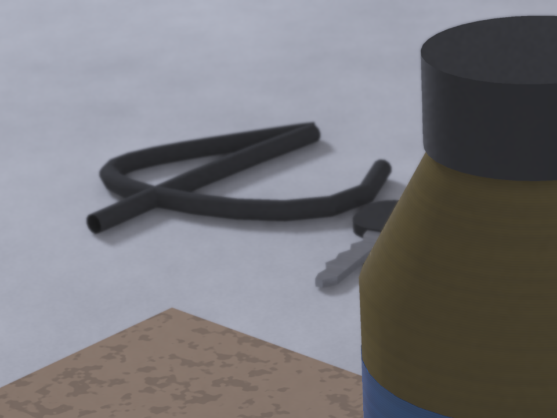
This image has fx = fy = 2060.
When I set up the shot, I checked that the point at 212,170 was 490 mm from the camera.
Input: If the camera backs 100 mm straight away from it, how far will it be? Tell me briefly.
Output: It works out to 590 mm.
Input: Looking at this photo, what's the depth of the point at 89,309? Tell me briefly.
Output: 429 mm.
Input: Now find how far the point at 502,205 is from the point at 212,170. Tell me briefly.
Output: It comes to 248 mm.
